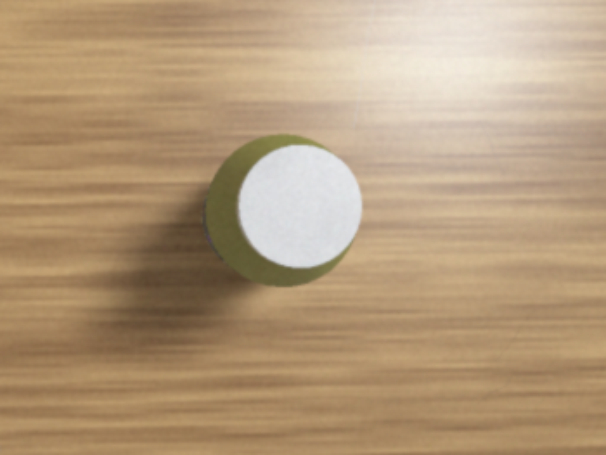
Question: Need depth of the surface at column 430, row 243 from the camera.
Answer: approximately 358 millimetres

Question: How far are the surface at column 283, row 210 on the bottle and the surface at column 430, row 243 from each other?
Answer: approximately 151 millimetres

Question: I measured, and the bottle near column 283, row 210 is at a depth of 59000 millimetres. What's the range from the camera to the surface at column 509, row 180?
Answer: approximately 362 millimetres

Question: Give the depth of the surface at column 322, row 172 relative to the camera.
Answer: approximately 219 millimetres

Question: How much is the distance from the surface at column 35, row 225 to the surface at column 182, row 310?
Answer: approximately 67 millimetres

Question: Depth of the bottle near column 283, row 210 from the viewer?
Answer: About 218 millimetres, going by the photo. Is 59000 millimetres a typo?

